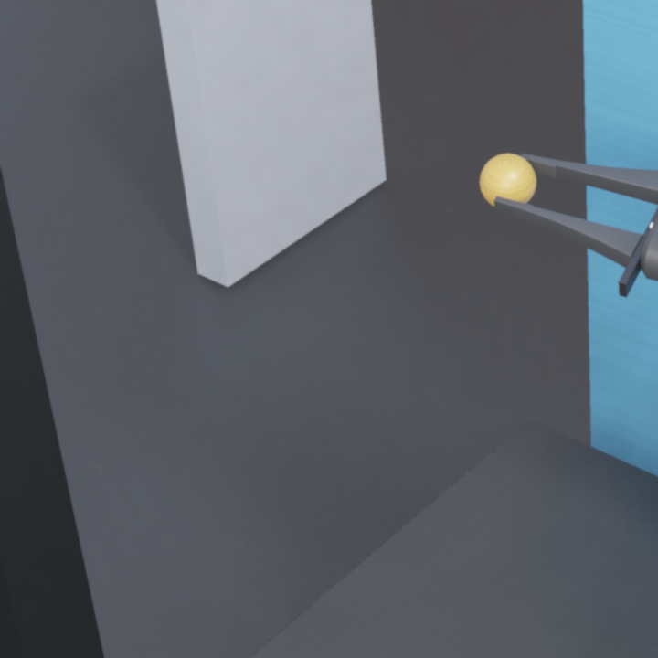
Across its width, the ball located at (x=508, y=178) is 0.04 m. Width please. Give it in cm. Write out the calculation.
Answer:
Actual size = 4.0 cm (as stated)
No estimate is needed, so the answer is 4.0 cm.
